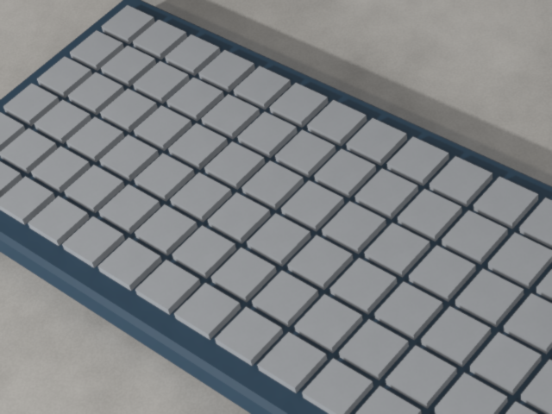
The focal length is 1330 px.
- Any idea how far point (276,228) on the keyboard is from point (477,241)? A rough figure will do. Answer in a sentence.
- The distance is about 7 cm.
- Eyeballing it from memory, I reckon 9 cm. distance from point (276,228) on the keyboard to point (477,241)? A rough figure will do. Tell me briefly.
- About 7 cm, straight-line.
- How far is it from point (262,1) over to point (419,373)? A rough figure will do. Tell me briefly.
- Straight line: 22 cm.
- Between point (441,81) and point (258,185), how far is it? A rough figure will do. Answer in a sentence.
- I get 10 cm.
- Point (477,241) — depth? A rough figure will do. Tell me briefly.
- Maybe 45 cm.
